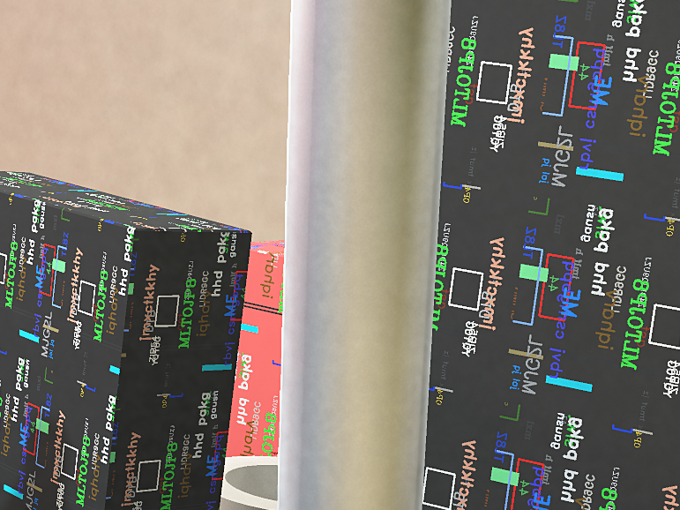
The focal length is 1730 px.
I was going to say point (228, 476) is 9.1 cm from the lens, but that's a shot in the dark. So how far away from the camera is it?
Roughly 92.6 cm.
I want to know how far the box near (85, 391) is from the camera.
65.9 cm from the camera.
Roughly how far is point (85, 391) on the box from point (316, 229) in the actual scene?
It comes to 20.7 cm.
